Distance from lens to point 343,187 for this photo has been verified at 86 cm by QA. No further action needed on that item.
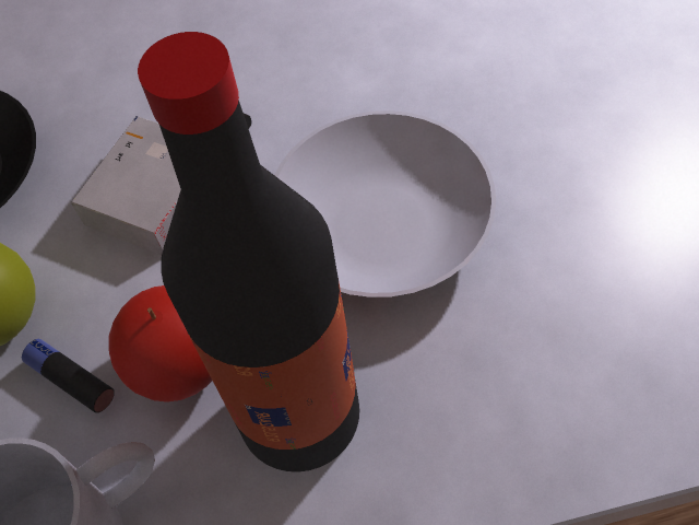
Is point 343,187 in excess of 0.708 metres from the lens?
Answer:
yes
